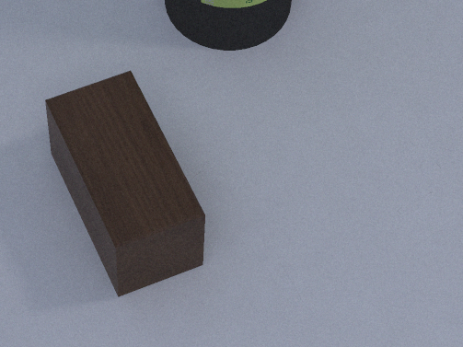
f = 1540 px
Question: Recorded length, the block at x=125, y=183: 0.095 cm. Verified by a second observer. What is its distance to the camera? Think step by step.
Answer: 0.095 cm can't be right, so I'll go by the picture.
Actual size ≈ 11.2 cm
Opposite edges: (82, 87), (171, 276)
Size in pixels = √((171 - 82)² + (276 - 87)²) = 209 px
Distance from the camera = focal length × actual size / size in pixels = 1540 × 11.2 / 209 = 82.5 cm
